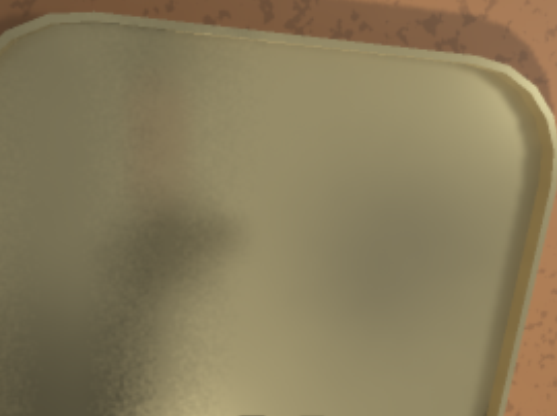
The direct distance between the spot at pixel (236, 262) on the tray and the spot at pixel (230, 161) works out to 0.036 m.
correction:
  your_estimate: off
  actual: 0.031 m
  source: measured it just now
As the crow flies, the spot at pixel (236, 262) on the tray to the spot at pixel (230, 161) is 0.031 m.
